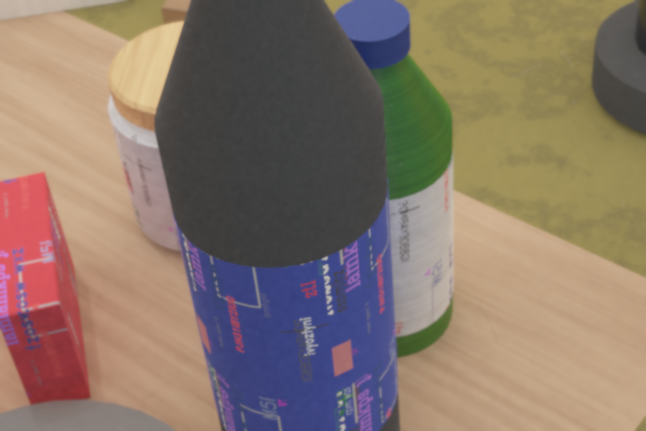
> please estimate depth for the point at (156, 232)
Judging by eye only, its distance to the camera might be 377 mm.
605 mm.
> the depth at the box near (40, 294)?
508 mm.
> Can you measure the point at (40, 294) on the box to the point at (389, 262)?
164 mm.
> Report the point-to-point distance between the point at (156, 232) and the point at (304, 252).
232 mm.
